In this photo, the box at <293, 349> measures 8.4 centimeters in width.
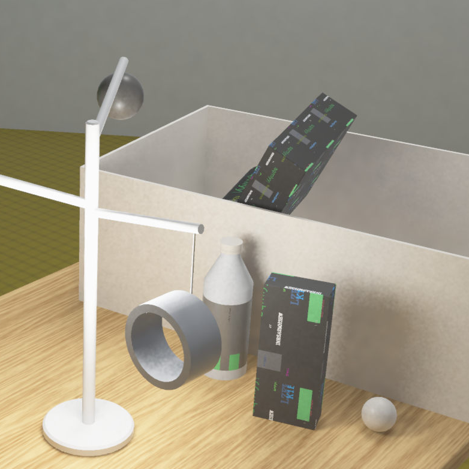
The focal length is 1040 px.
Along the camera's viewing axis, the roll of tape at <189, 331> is 105 centimeters out.
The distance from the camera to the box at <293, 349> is 126.7 centimeters.
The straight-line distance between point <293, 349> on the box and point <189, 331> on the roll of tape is 26.4 centimeters.
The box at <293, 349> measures 8.4 centimeters across.
